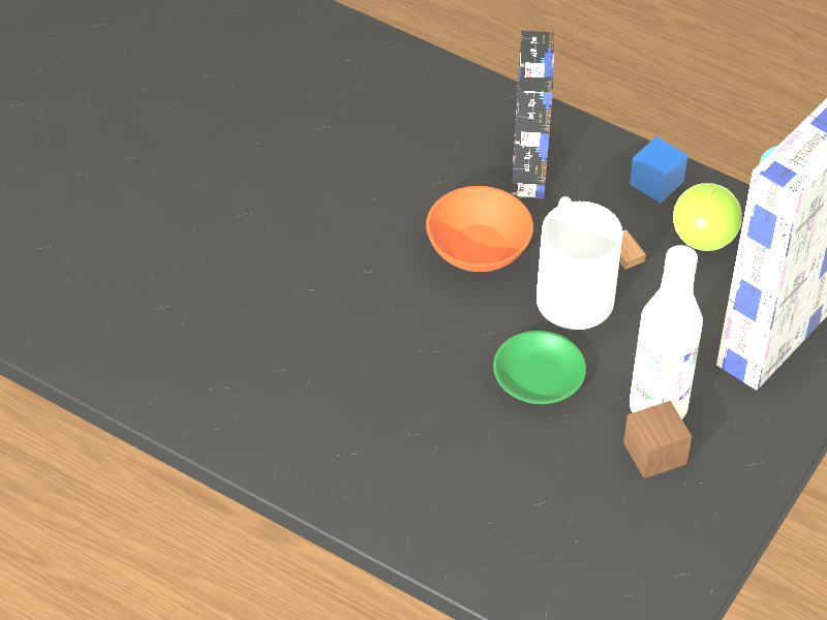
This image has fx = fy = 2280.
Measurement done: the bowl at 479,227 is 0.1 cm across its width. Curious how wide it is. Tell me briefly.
Roughly 0.1 metres. The 0.1 cm figure must have the wrong number or unit.
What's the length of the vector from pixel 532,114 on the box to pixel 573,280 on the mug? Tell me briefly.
It comes to 0.2 metres.
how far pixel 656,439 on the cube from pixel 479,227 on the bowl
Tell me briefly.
I get 0.4 metres.
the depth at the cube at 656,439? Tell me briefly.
2.2 metres.
